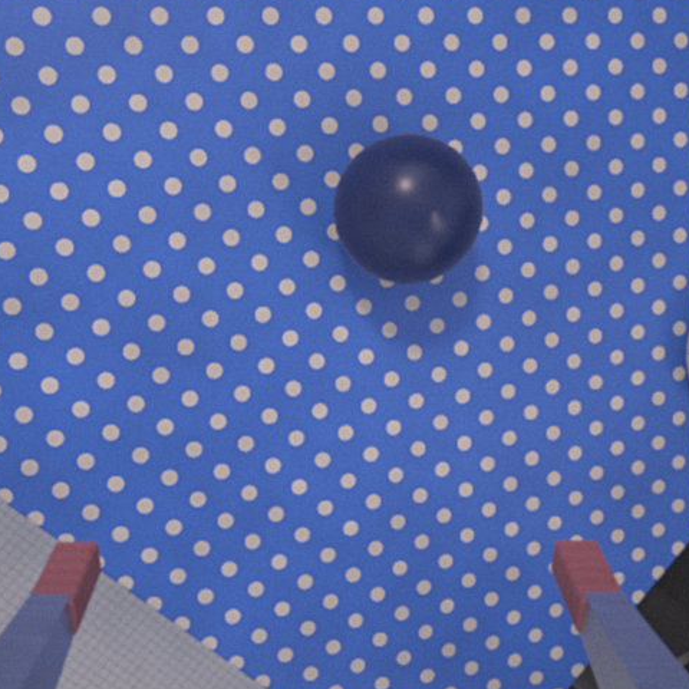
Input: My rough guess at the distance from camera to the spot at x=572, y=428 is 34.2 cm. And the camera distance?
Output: 41.5 cm.
